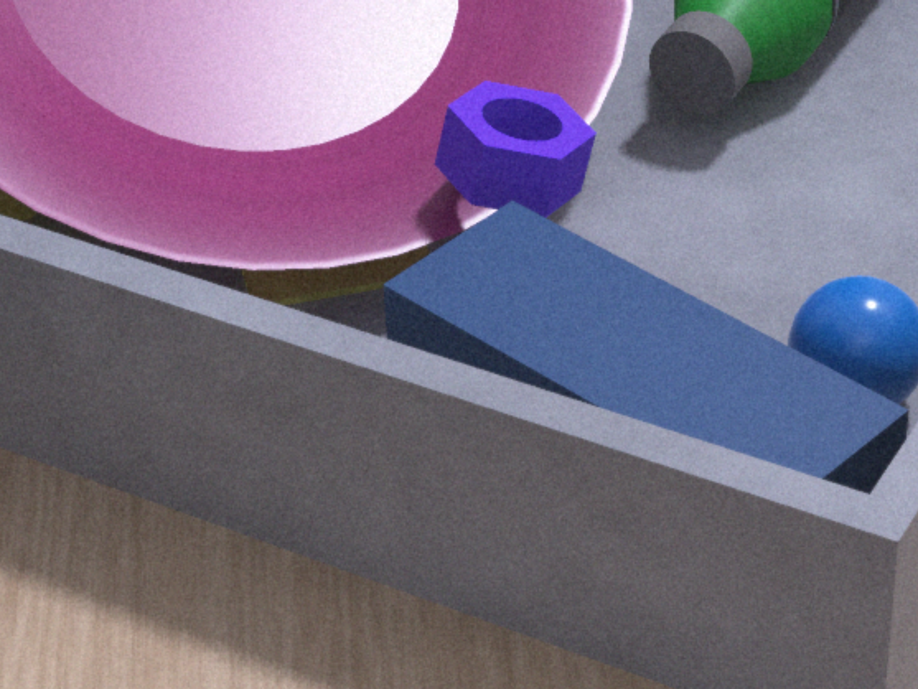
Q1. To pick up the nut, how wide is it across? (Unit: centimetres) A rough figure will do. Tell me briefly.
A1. In reality, the nut is 4 centimetres wide.

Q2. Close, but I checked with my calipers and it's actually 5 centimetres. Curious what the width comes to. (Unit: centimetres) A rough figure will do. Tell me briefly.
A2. Width-wise, the nut comes in at 5 centimetres.

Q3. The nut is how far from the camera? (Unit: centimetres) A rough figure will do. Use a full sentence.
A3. The distance from the camera to the nut is 95 centimetres.

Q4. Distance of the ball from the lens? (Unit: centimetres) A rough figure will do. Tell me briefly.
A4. The camera depth at the ball is 91 centimetres.

